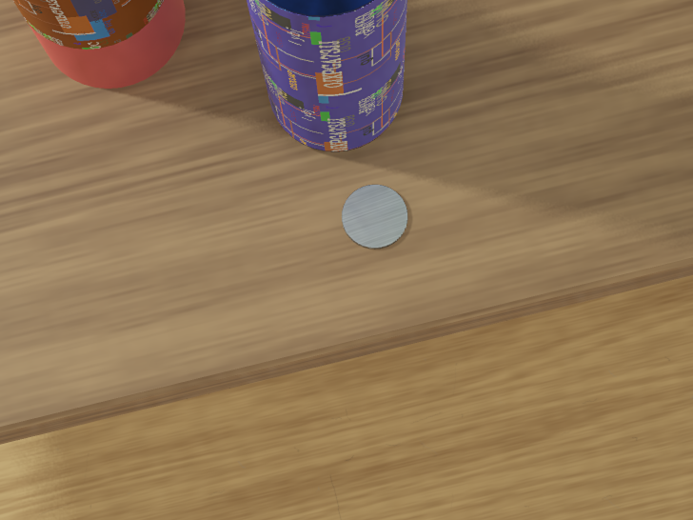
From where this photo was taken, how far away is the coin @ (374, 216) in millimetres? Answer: Around 501 mm
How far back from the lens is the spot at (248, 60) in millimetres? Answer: Around 520 mm
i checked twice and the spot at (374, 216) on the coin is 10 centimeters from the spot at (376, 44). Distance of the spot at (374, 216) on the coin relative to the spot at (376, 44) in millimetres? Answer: 100 mm
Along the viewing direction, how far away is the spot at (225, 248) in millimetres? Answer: Around 508 mm
